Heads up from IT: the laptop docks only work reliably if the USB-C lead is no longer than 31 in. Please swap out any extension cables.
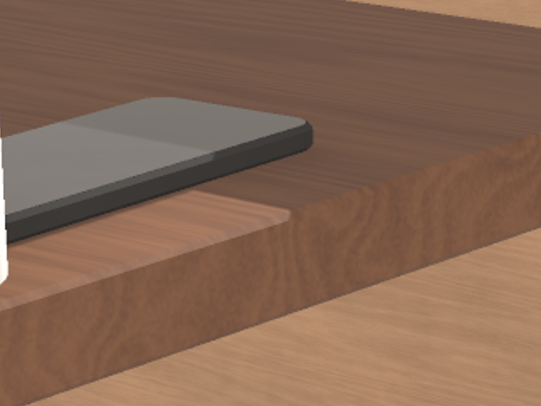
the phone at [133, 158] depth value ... 35.7 in.
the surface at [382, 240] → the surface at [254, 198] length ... 1.6 in.
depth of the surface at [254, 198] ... 35 in.
